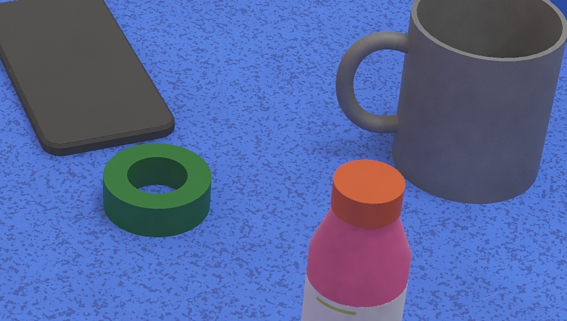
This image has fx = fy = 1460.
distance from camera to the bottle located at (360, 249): 60.6cm.
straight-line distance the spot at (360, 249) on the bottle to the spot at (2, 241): 22.7cm.
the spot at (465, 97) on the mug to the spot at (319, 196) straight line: 9.8cm.
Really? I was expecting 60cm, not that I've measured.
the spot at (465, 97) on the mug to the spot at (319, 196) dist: 9.8cm.
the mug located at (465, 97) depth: 76.2cm.
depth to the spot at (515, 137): 77.9cm.
